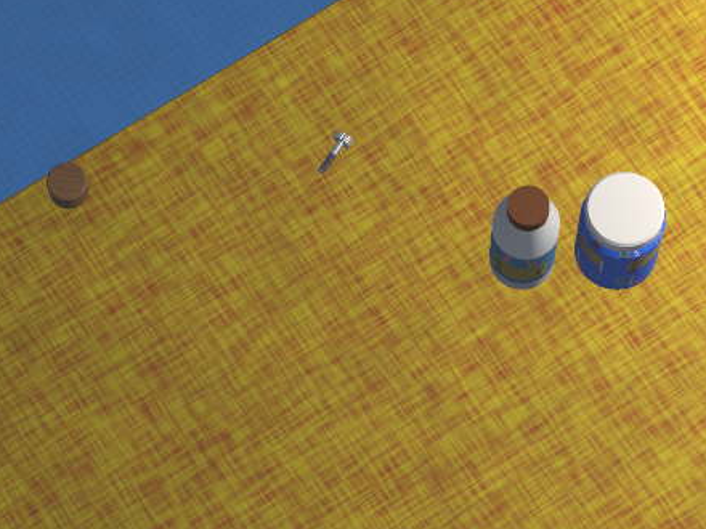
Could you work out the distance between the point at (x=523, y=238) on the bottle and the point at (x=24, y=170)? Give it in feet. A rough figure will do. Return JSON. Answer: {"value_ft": 4}
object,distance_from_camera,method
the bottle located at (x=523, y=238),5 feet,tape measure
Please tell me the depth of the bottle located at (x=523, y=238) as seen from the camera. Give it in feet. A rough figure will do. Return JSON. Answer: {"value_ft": 5}
